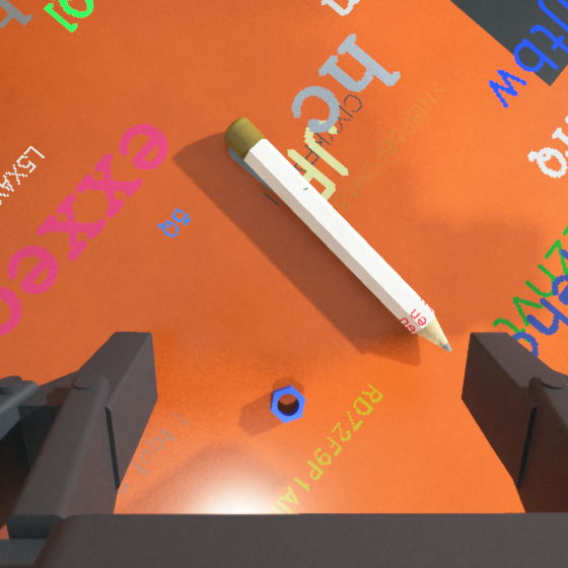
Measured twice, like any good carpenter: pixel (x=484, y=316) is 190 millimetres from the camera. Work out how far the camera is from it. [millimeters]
190 millimetres
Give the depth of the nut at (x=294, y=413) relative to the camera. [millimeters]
177 millimetres
